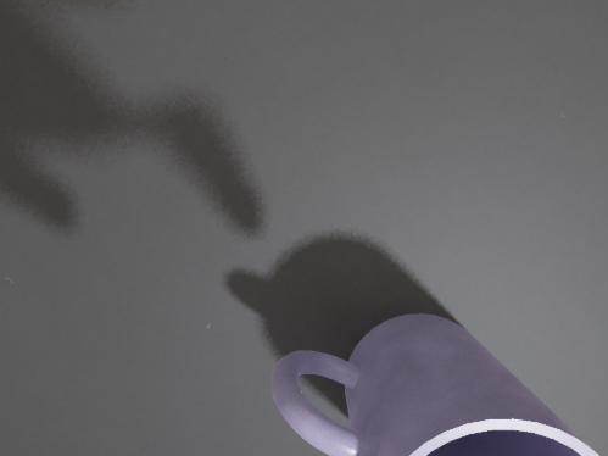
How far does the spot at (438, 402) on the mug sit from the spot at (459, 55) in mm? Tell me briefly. Straight line: 158 mm.
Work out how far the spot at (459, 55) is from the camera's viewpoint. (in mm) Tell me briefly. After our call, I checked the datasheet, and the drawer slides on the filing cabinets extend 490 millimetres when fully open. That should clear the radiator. 240 mm.
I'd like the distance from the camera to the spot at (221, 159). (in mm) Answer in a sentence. That's 245 mm.
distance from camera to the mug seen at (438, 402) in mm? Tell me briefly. 157 mm from the camera.
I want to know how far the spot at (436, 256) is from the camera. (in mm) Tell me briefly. 248 mm from the camera.
